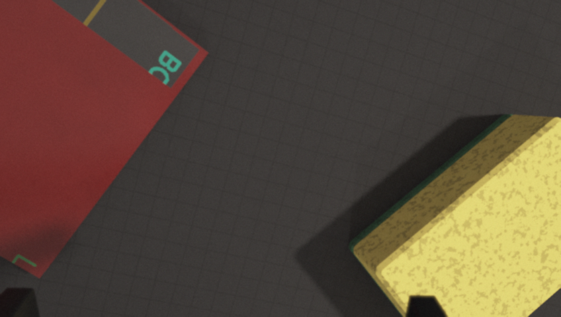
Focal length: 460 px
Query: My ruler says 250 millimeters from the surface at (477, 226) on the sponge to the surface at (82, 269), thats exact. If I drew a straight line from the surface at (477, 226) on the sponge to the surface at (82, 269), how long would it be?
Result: 250 millimeters
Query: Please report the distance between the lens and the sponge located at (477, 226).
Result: 287 millimeters
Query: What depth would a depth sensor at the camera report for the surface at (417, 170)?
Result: 332 millimeters
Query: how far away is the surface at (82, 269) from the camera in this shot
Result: 296 millimeters
